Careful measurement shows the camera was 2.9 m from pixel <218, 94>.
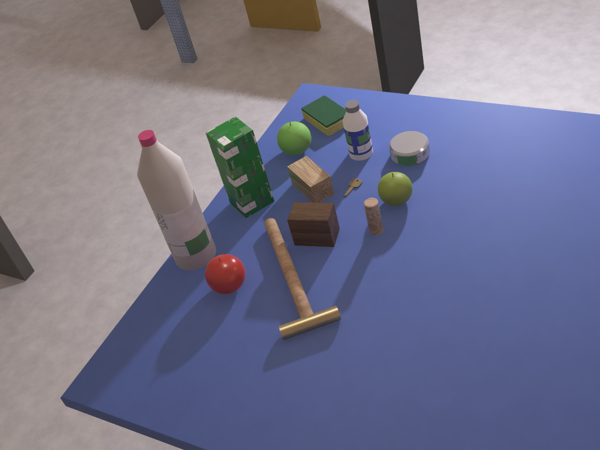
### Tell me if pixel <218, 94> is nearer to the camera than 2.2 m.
no

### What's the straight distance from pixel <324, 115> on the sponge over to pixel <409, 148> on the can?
0.2 m

